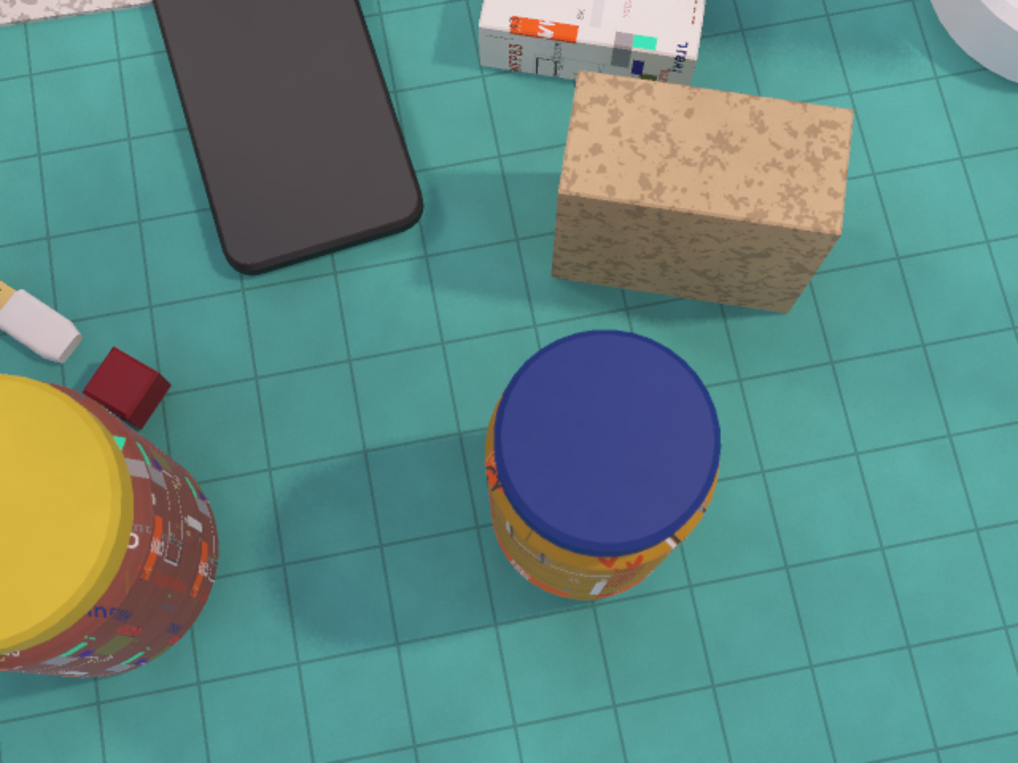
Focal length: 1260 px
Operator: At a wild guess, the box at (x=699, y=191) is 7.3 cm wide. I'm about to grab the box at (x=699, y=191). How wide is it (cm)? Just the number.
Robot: 8.3
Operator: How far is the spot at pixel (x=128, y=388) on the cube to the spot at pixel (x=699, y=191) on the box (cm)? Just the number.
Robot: 19.7
